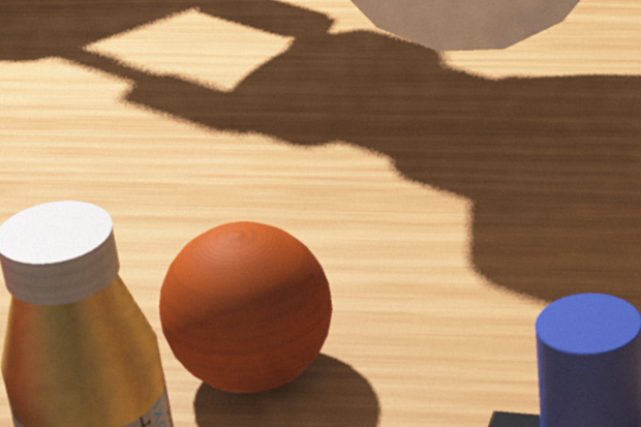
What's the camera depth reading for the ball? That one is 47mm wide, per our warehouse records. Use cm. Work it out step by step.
Actual size = 4.7 cm, as given
Edges: (159, 307), (332, 307)
Apparent size = 332 - 159 = 173 px
Focal length ~ 2030 px
Distance = focal length * actual size / apparent size = 2030 * 4.7 / 173 = 55.2 cm
